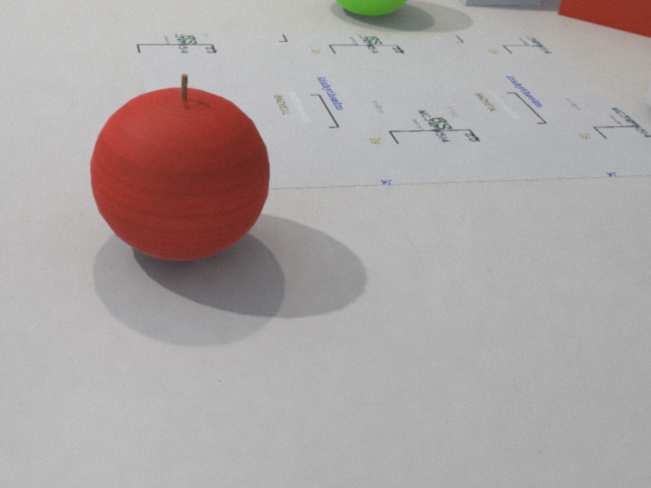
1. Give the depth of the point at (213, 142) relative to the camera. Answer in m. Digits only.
0.351
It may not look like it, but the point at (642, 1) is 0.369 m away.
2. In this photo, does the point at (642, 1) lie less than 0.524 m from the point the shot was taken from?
Yep
